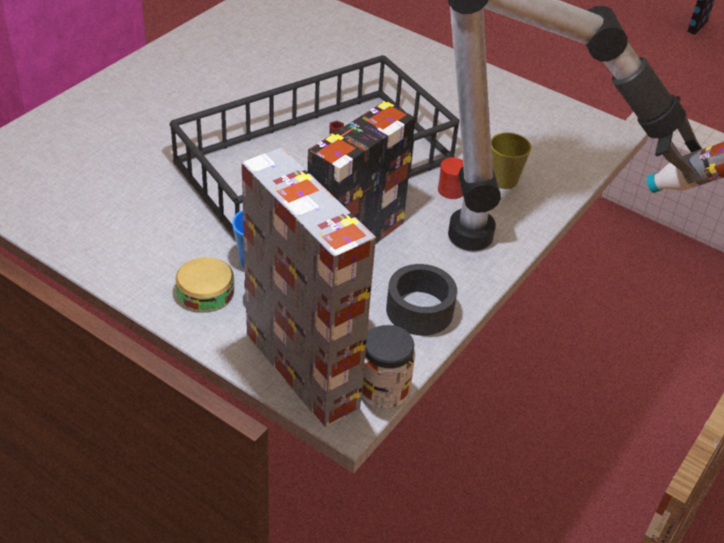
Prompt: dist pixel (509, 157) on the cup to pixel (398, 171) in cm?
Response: around 22.6cm

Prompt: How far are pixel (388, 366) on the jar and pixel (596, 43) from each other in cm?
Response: around 54.6cm

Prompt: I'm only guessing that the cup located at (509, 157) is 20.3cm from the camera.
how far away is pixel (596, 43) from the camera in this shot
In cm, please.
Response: around 141.4cm

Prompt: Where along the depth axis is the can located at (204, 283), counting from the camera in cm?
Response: around 145.5cm

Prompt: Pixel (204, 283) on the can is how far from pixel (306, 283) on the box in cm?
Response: around 30.3cm

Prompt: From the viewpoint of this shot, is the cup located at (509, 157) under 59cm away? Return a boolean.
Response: false

